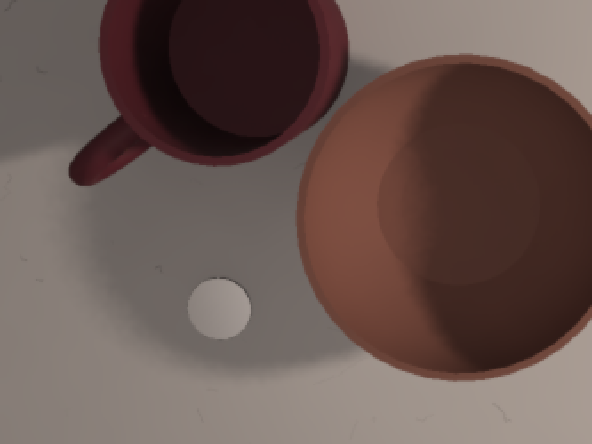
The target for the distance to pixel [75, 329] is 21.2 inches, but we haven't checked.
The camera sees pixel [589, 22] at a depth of 15 inches.
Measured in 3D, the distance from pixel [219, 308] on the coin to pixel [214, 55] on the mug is 3.9 inches.
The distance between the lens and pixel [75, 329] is 16.8 inches.
